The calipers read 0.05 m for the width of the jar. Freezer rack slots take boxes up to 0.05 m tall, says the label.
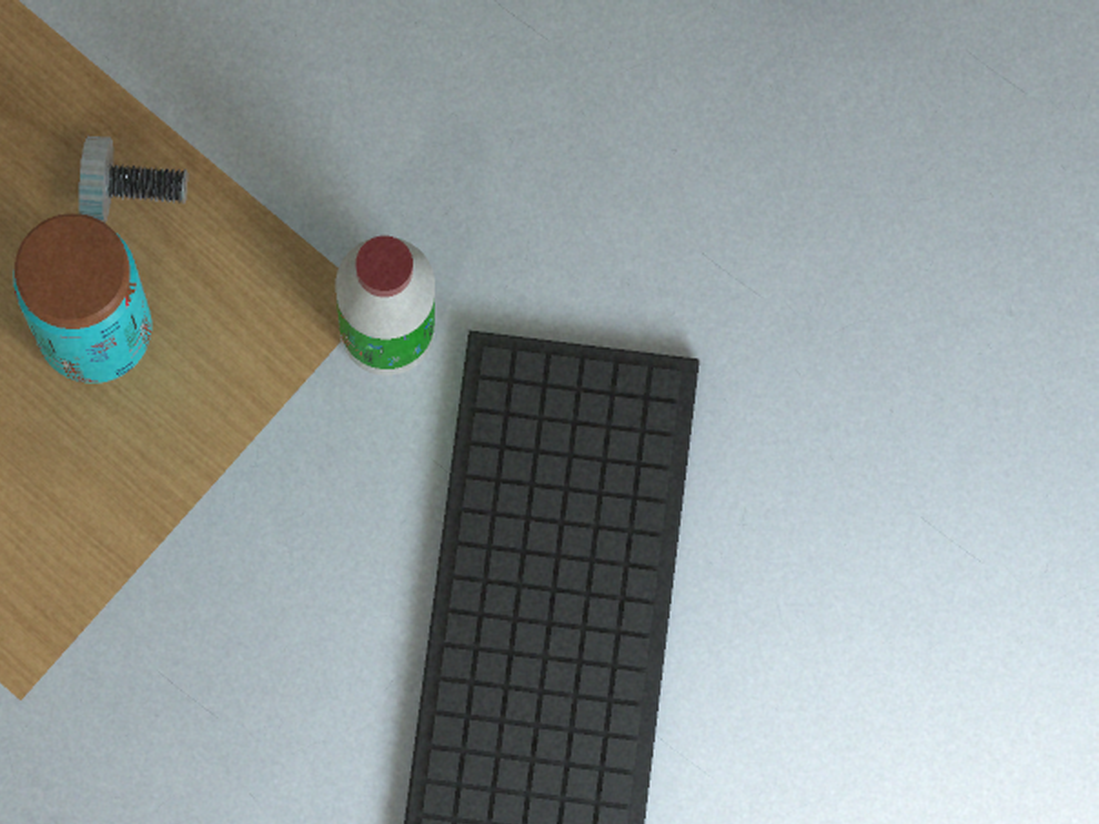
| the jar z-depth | 1.44 m |
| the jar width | 0.05 m |
